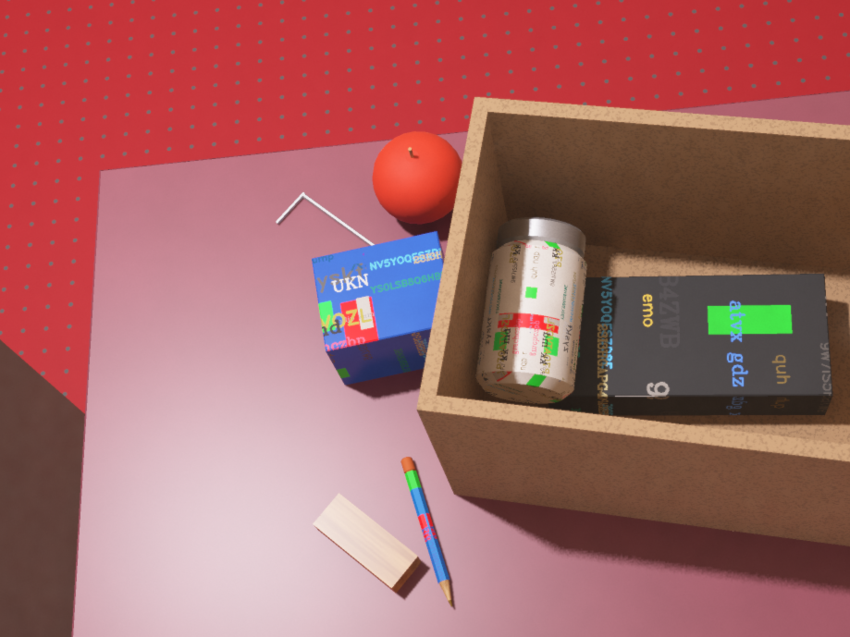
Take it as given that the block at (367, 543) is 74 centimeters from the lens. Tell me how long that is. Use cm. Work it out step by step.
Distance ~ 74.0 cm, as given
Opposite edges: (326, 509), (409, 576)
Span in pixels = sqrt((409 - 326)**2 + (576 - 509)**2) = 107 px
Focal length ~ 1340 px
True span = distance * span in pixels / focal length = 74.0 * 107 / 1340 = 5.9 cm
